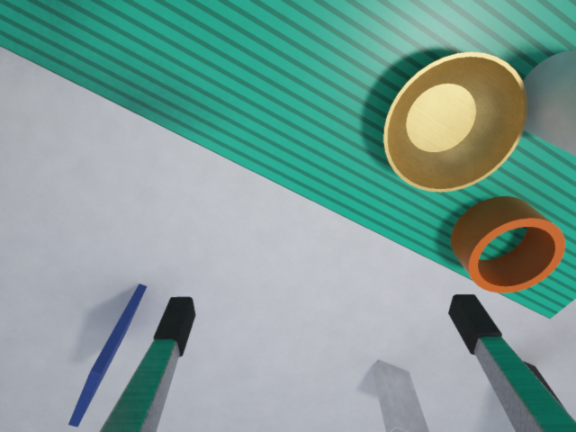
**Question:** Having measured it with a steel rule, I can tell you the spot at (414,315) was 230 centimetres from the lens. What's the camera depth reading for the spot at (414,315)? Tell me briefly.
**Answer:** Using the given value, 230 centimetres.

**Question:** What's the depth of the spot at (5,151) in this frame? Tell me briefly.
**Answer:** That's 176.2 centimetres.

